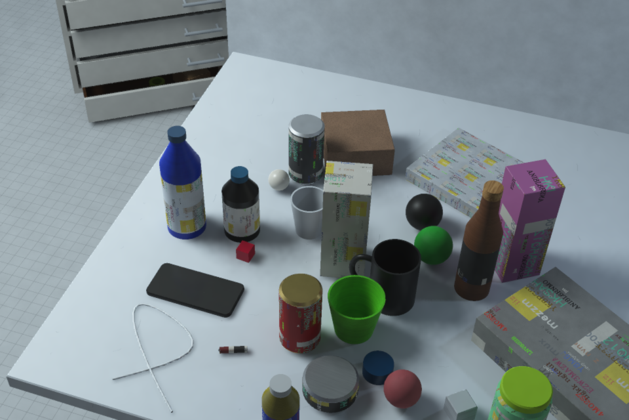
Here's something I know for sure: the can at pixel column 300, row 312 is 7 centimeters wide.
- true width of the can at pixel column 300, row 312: 7 centimeters
